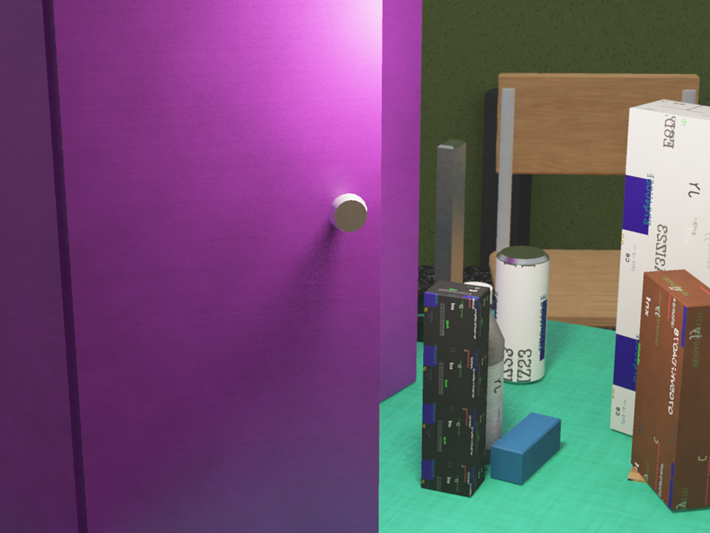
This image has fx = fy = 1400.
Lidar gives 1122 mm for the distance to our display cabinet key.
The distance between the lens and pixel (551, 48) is 4238 mm.
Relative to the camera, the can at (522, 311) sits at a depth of 1393 mm.
